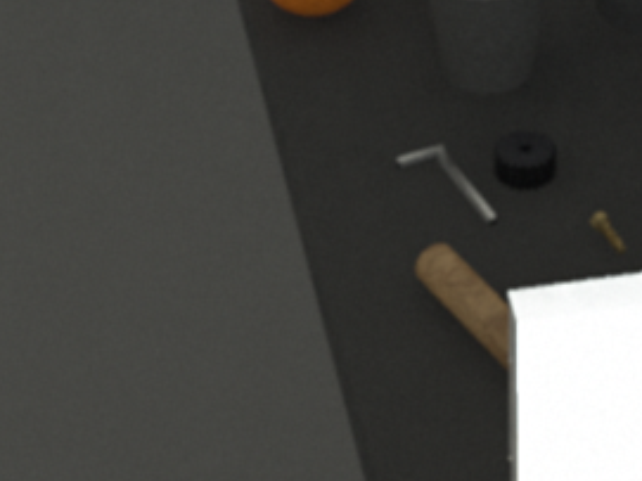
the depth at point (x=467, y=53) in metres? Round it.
2.9m

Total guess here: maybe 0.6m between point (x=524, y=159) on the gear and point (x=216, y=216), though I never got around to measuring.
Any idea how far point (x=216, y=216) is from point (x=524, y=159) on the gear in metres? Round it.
1.1m

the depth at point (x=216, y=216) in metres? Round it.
3.9m

